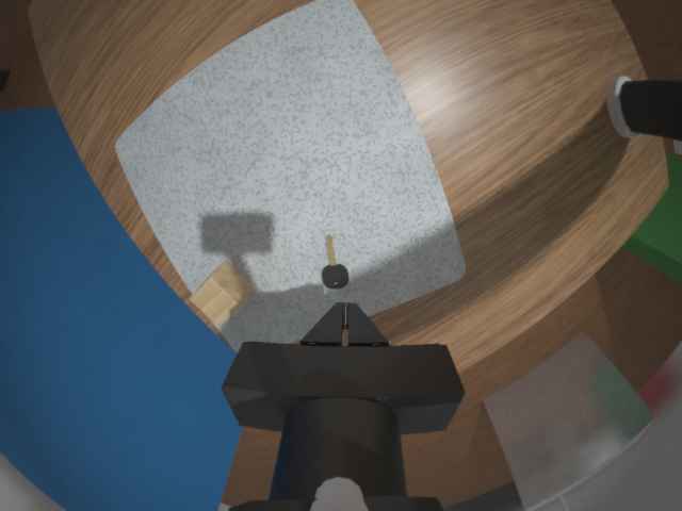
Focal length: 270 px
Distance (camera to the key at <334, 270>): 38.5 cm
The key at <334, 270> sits 38.5 cm from the camera.
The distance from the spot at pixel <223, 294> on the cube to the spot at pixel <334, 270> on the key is 16.2 cm.
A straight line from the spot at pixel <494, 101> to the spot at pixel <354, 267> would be 32.3 cm long.
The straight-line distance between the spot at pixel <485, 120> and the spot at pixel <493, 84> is 6 cm.
